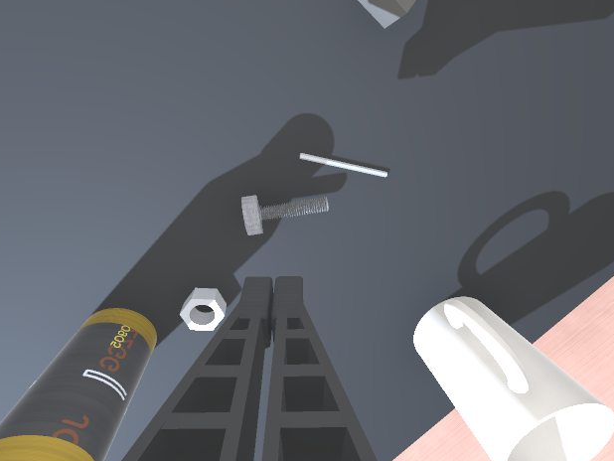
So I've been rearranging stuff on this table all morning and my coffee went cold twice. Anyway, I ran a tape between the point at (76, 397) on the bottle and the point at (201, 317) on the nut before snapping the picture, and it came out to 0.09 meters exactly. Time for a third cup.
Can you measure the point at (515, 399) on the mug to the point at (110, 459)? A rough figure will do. Straight line: 0.37 meters.
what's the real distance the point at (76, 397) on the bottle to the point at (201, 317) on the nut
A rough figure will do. 0.09 meters, as you mentioned.
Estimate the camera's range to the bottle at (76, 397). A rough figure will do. 0.16 meters.
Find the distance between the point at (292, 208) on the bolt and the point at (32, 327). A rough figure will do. Straight line: 0.23 meters.
